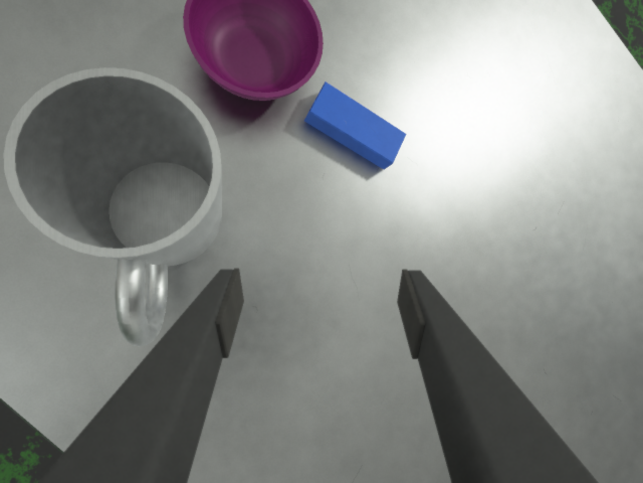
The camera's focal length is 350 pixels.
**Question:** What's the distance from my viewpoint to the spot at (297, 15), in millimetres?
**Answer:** approximately 231 millimetres

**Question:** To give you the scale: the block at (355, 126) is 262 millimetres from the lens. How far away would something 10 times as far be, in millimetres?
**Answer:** 2620 millimetres

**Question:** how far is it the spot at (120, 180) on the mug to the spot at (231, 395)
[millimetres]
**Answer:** approximately 160 millimetres

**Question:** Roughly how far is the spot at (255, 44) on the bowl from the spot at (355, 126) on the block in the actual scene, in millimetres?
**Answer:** approximately 95 millimetres

